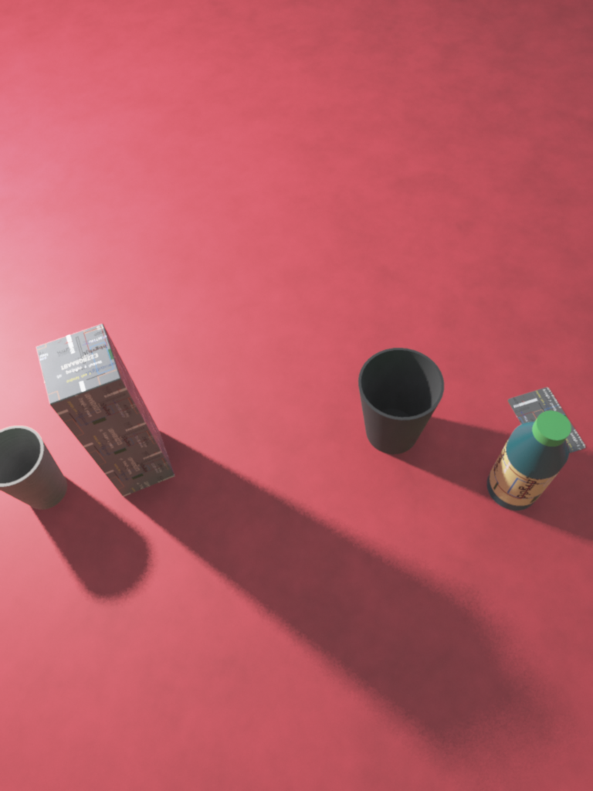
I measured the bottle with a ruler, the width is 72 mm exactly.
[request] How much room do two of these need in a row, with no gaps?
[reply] 144 mm
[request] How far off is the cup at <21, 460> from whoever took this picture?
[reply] 875 mm
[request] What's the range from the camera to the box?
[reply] 705 mm
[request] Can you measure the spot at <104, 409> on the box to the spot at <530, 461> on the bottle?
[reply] 517 mm
